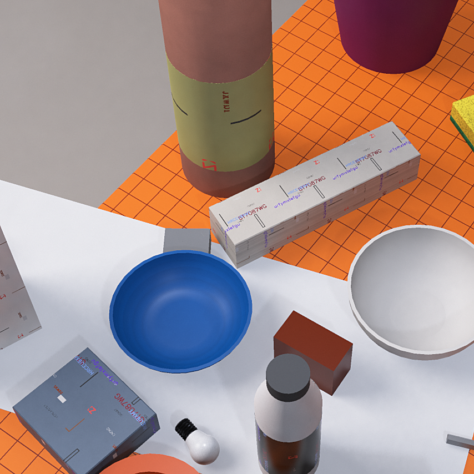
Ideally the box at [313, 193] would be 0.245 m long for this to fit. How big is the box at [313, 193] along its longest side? ~0.199 m
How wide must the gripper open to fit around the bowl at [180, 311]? ~0.117 m
